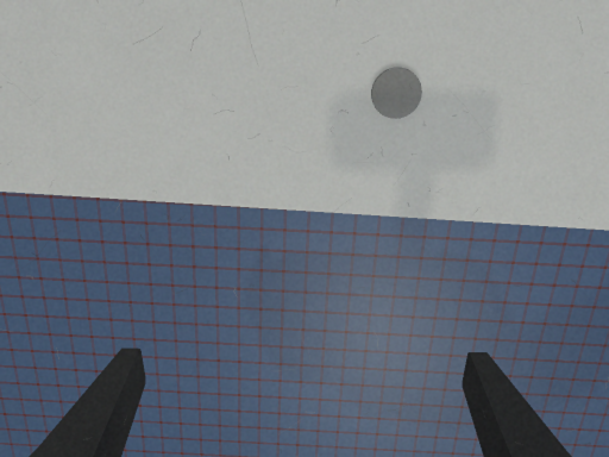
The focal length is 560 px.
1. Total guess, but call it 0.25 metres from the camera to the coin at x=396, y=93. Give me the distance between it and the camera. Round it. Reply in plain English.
About 0.24 metres from the camera.
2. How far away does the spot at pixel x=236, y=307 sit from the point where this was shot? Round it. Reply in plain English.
Around 0.28 metres.
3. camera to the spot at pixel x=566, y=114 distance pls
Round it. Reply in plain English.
Somewhere near 0.24 metres.
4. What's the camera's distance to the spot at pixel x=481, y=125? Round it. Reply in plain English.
Close to 0.24 metres.
